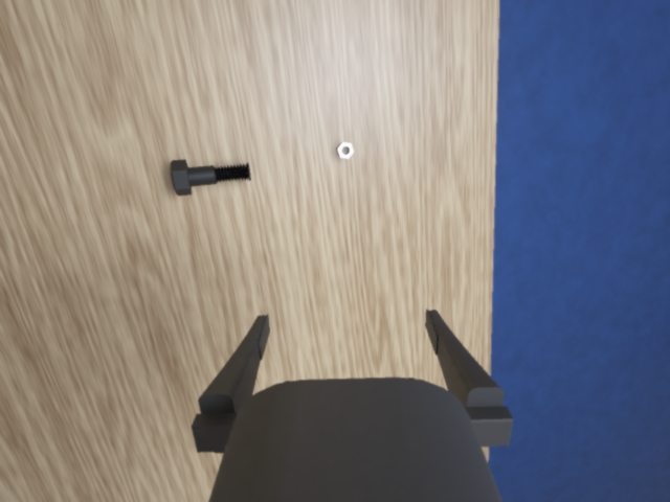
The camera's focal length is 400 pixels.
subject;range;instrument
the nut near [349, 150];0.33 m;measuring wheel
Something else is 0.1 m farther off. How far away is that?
0.43 m.
